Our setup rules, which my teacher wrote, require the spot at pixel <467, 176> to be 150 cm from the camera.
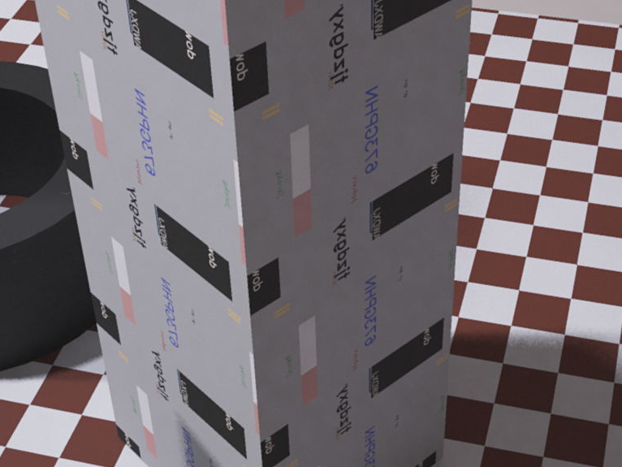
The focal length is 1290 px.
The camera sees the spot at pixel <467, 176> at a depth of 47.7 cm.
